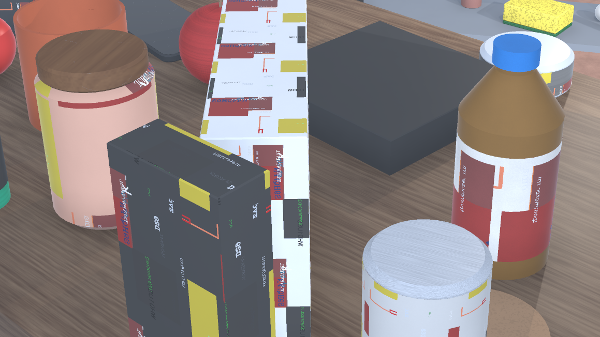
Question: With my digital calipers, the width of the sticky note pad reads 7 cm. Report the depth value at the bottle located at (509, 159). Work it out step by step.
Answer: Real span ≈ 6.7 cm
Opposite edges: (455, 153), (559, 160)
Apparent span = √((559 − 455)² + (160 − 153)²) = 104 px
Focal length ≈ 1060 px
Distance from the camera = focal length × real span ÷ apparent span = 1060 × 6.7 ÷ 104 = 68.3 cm
